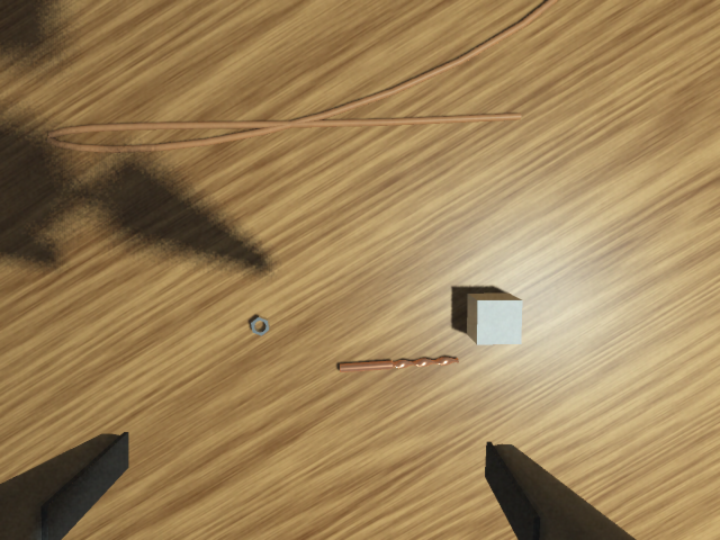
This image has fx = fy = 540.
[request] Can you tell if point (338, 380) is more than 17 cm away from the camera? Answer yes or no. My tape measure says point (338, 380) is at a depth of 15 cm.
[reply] No
